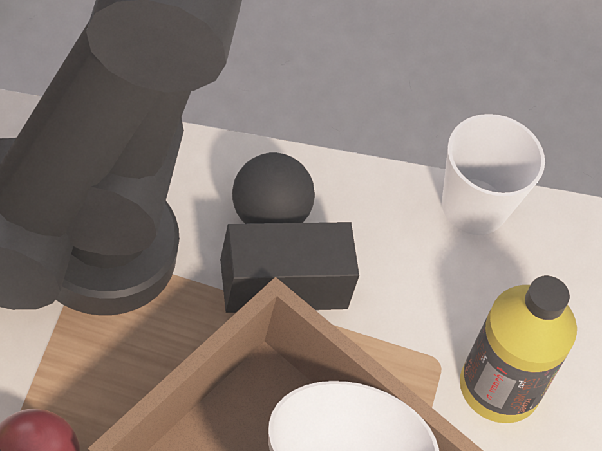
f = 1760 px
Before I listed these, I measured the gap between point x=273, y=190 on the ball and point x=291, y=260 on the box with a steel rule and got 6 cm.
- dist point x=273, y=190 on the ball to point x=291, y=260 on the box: 6 cm
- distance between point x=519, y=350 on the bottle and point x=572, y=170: 142 cm
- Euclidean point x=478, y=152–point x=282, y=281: 22 cm
